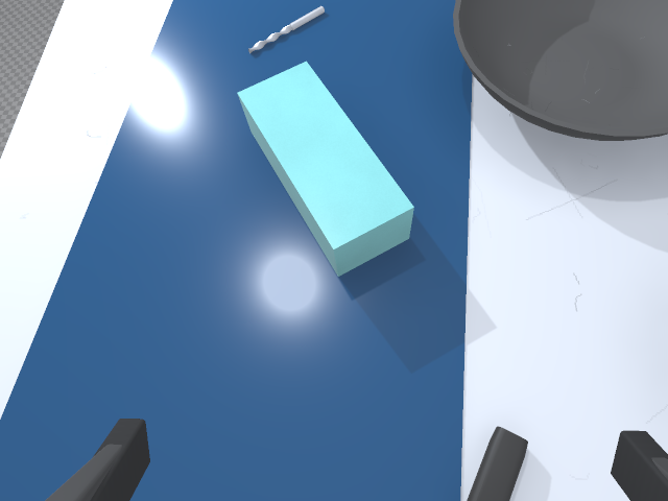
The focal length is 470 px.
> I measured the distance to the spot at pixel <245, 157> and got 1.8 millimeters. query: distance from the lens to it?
I think there's been a mix-up: it looks like 272 millimeters, not 1.8 millimeters.
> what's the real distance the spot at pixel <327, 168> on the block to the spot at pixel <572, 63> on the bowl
169 millimeters
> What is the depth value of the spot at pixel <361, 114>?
279 millimeters
